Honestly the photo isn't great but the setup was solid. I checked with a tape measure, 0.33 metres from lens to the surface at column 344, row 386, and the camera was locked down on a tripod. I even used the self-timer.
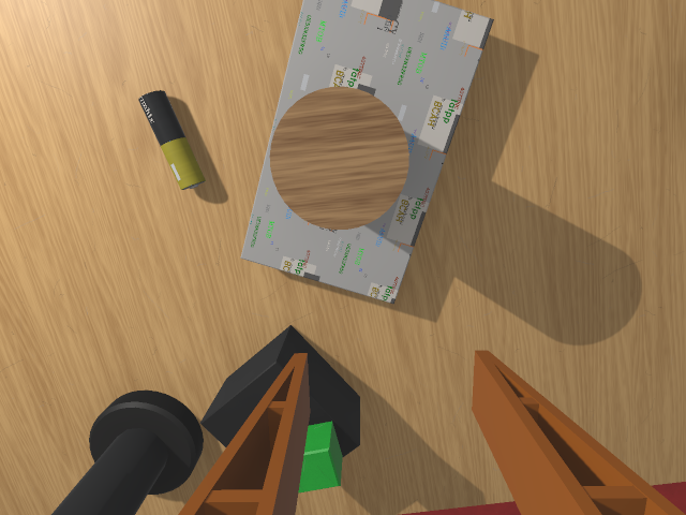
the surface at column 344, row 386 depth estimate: 0.33 metres
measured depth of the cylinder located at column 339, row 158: 0.19 metres
